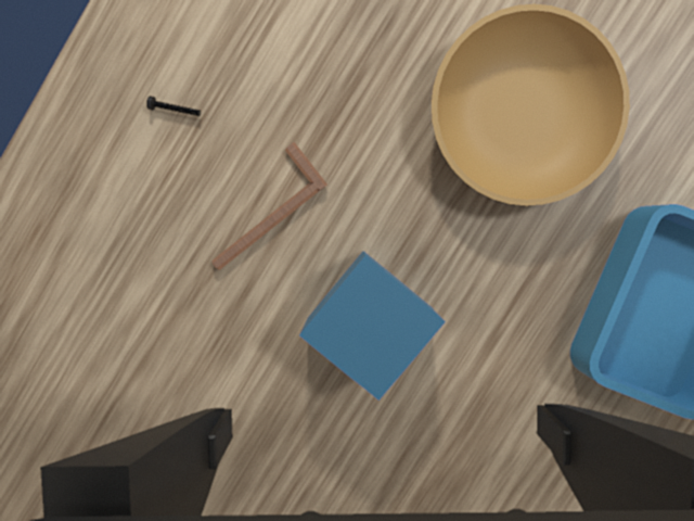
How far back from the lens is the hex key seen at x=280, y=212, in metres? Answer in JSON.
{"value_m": 0.29}

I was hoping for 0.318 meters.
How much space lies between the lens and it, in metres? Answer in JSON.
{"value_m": 0.29}

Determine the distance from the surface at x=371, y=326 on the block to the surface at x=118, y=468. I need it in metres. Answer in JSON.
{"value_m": 0.166}

